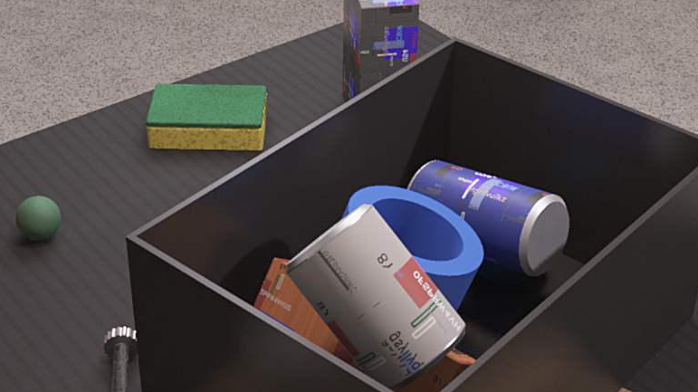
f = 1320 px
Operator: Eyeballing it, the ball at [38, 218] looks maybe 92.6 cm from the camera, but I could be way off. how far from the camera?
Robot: approximately 116.1 cm
